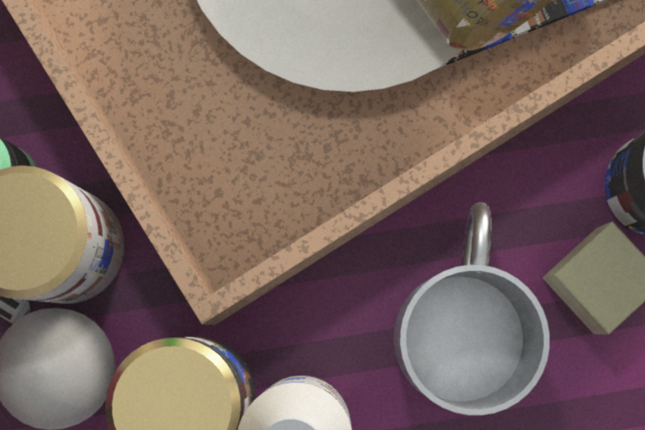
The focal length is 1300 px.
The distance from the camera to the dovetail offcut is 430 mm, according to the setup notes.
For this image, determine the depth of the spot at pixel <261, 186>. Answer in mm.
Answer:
Maybe 763 mm.
